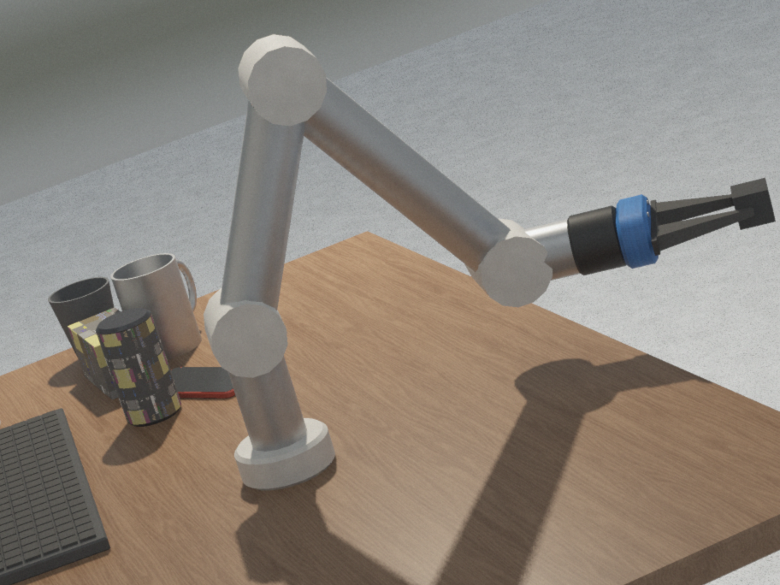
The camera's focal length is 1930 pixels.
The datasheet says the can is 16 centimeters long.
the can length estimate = 16 centimeters
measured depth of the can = 263 centimeters
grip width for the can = 8 centimeters
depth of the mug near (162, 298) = 288 centimeters
